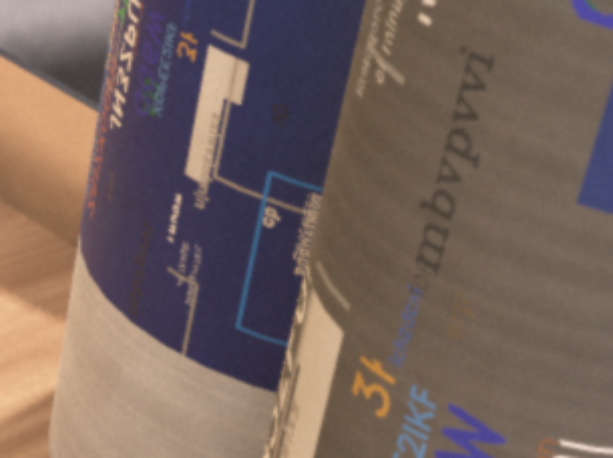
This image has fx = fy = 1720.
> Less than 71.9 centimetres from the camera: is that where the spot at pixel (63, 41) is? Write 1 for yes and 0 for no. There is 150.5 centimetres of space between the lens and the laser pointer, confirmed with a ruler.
1
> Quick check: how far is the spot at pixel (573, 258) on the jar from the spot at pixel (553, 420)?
1.9 centimetres
